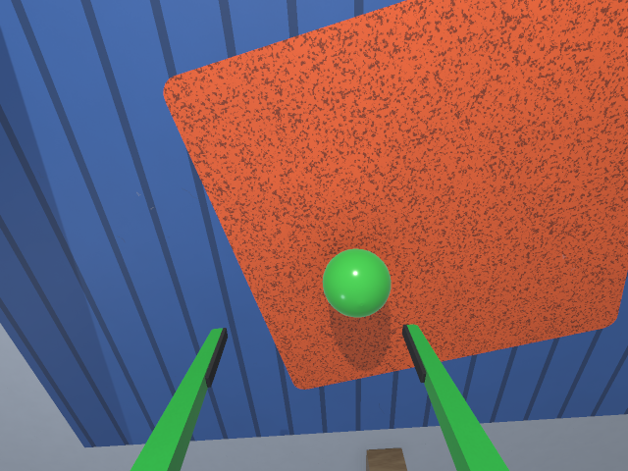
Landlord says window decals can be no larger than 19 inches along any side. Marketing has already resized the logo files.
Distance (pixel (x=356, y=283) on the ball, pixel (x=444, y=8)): 6 inches.
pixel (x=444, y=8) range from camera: 6 inches.
